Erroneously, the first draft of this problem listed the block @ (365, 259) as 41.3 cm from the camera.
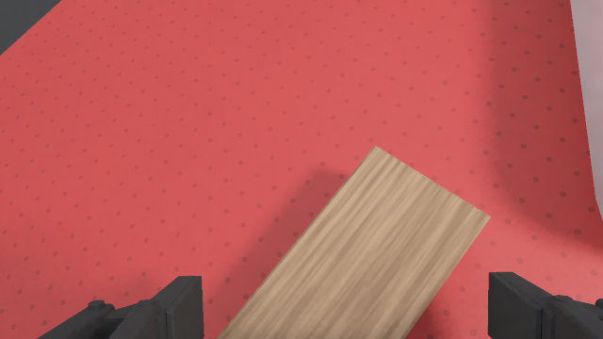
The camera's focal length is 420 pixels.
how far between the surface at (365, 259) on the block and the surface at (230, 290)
8.5 cm
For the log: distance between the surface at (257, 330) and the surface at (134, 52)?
22.5 cm
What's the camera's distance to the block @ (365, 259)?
16.3 cm
